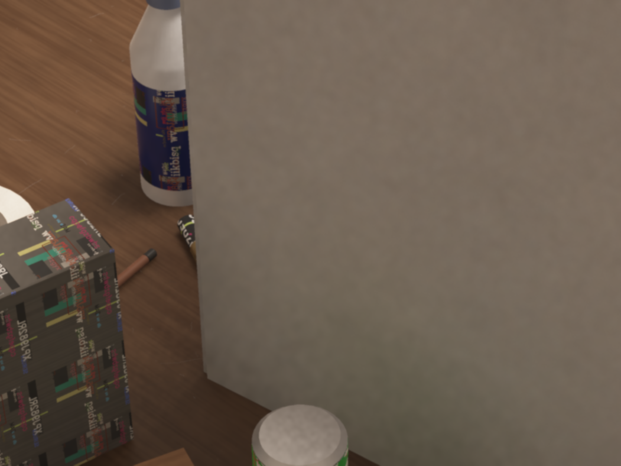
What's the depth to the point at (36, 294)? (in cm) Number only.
111
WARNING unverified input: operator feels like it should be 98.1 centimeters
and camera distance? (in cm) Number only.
111
